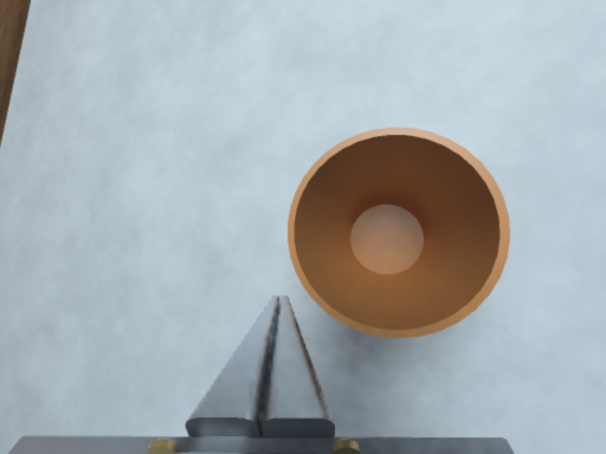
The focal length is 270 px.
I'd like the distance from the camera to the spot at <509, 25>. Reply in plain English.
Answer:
Roughly 0.19m.
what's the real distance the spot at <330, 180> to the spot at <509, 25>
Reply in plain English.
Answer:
approx 0.188m
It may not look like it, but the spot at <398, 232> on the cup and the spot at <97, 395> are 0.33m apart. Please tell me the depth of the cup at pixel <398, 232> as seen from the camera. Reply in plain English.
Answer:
It's 0.197m away.
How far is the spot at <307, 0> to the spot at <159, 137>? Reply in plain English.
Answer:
0.189m
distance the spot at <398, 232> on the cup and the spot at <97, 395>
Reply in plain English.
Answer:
From what you told me, 0.33m.
